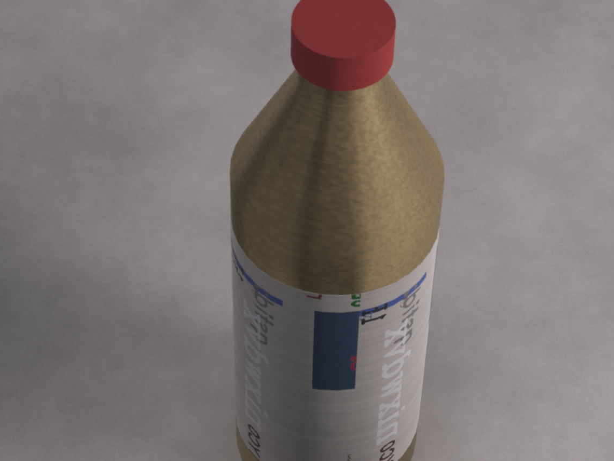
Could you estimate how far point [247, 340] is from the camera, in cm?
Looks like 60.9 centimeters.
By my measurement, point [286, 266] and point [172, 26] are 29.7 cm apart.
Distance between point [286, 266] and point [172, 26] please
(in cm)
Based on your figure, 29.7 centimeters.
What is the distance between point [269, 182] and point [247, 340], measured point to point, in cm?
8.1 centimeters
